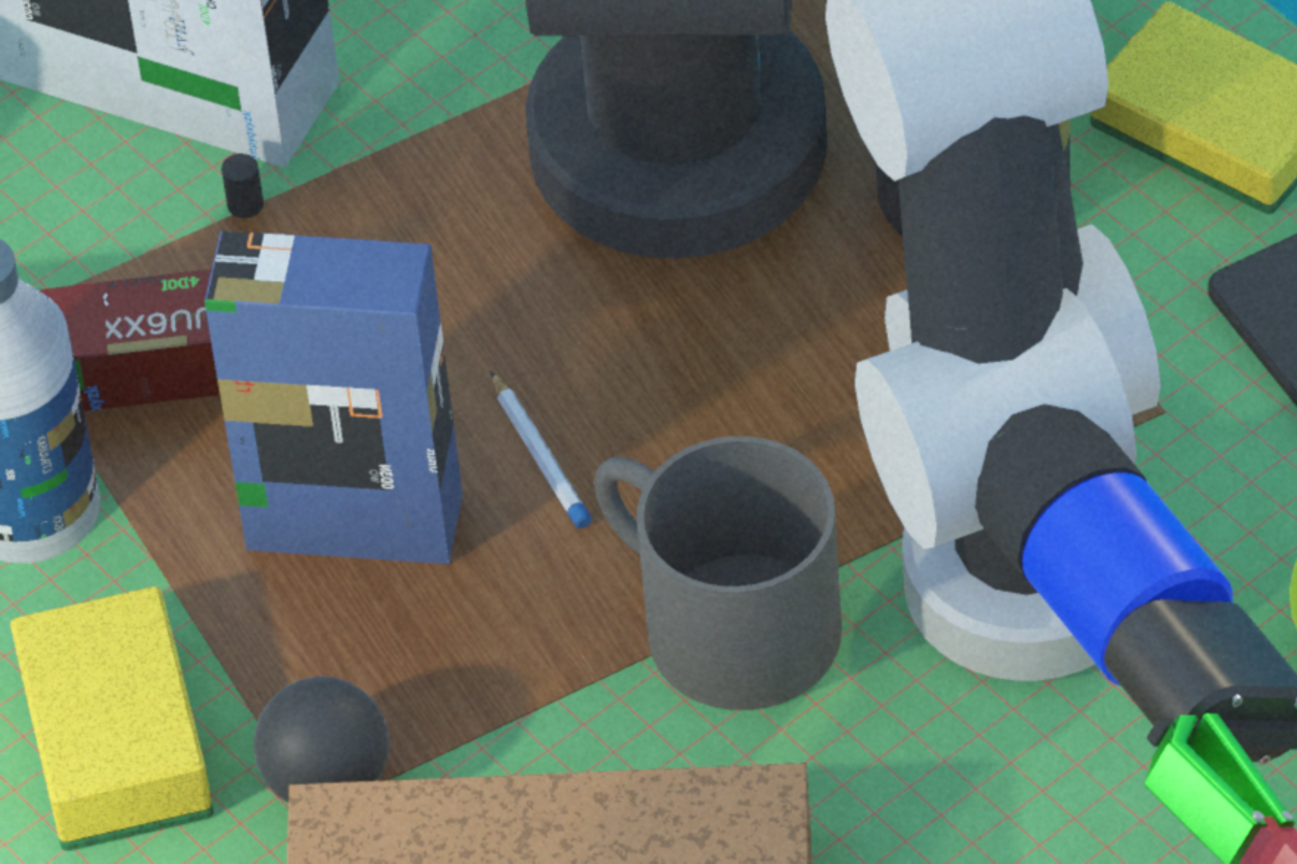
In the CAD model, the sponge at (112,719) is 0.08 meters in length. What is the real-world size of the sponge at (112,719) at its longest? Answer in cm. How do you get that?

Real size = 8.0 cm (from the question)
So the length is 8.0 cm.
